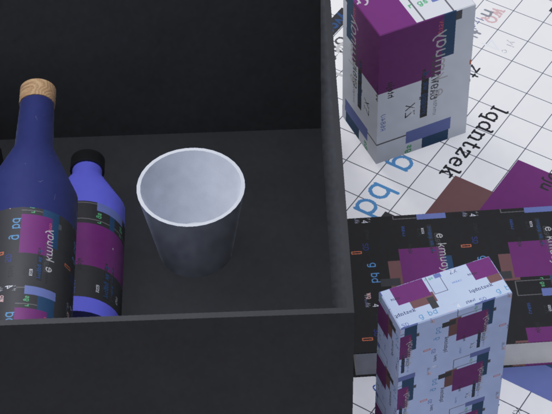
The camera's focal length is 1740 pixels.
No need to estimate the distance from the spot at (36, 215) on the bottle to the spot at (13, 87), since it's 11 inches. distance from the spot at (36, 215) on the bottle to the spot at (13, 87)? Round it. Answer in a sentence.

From the spot at (36, 215) on the bottle to the spot at (13, 87) it is 11 inches.

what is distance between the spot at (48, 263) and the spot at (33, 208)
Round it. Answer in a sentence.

The vector from the spot at (48, 263) to the spot at (33, 208) has a length of 2 inches.

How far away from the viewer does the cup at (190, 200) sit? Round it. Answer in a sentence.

The range from the camera to the cup at (190, 200) is 68 inches.

